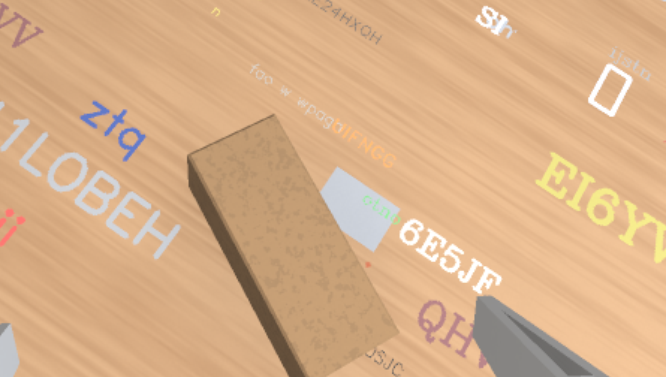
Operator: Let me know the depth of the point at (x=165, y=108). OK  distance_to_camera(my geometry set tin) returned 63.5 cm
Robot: 18.8 cm.
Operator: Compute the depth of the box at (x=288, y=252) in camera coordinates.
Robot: 15 cm.
